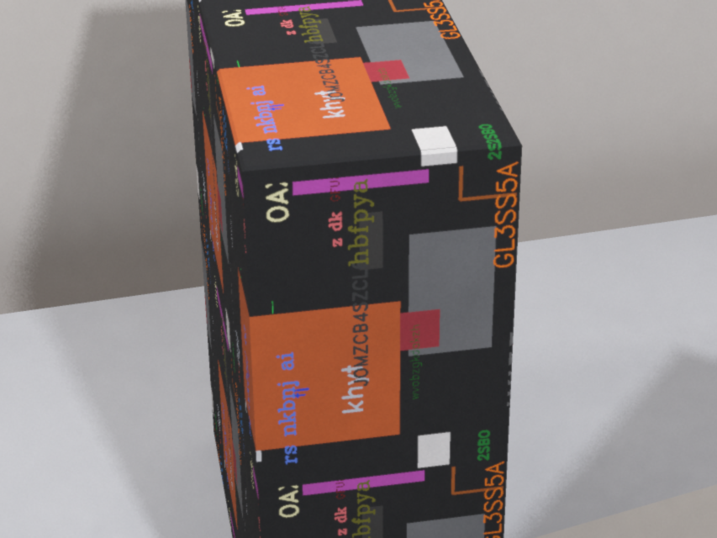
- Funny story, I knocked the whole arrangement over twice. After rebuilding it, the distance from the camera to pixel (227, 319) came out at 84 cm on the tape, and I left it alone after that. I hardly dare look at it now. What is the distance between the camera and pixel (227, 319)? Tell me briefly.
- The stated value is 84 cm.
